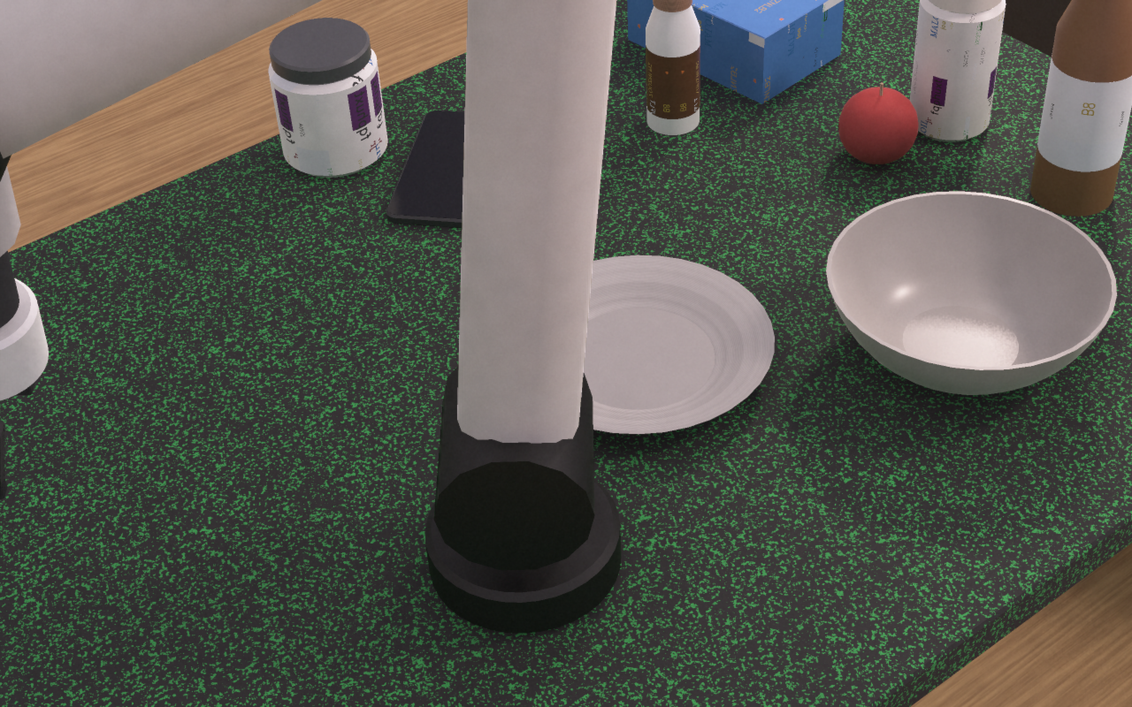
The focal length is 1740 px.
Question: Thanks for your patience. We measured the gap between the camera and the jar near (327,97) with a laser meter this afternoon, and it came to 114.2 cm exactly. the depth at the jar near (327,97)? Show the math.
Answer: Distance from the camera = 114.2 cm (given)
Answer: 114.2 cm
